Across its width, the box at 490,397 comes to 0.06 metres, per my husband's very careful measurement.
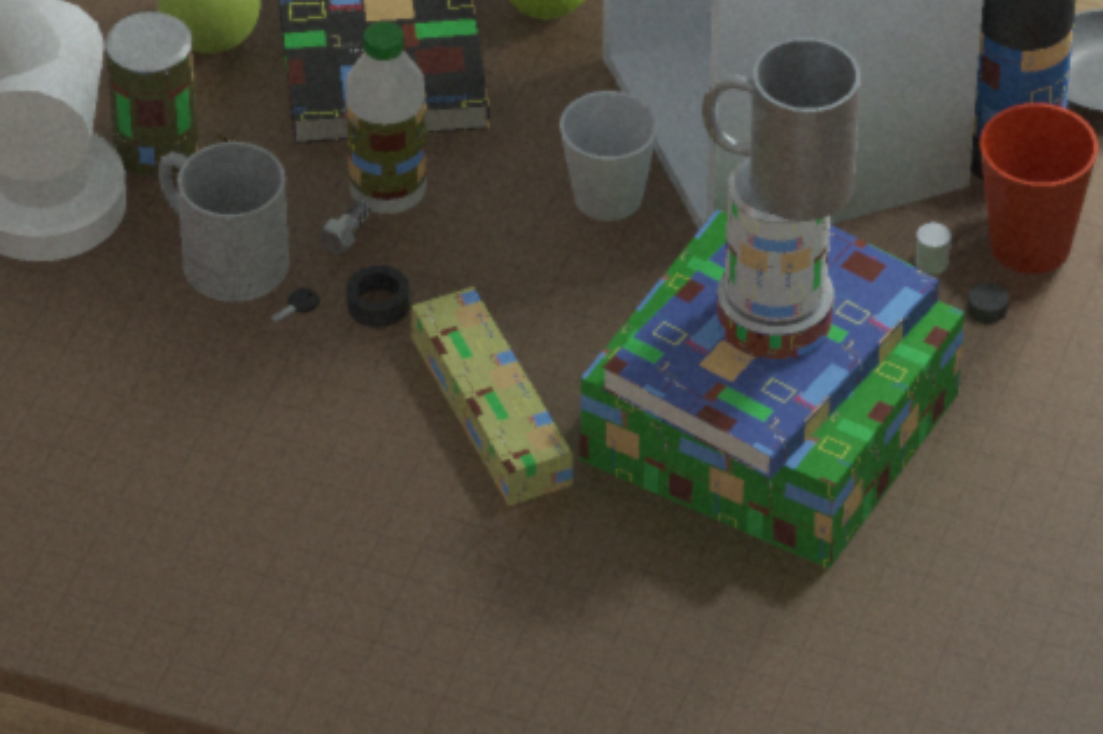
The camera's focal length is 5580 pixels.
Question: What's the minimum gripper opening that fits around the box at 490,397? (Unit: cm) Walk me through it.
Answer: Actual size = 6.0 cm, as given
There's nothing to calculate: the width is 6.0 cm.
